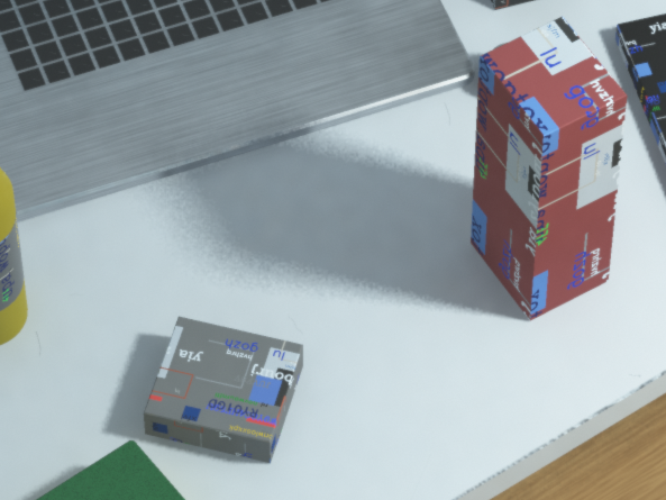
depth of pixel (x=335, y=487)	2.52 m
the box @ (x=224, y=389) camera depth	2.54 m
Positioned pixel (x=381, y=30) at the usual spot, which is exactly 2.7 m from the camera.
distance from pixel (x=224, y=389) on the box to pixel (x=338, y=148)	0.23 m
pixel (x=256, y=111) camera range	2.66 m
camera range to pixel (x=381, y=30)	2.7 m
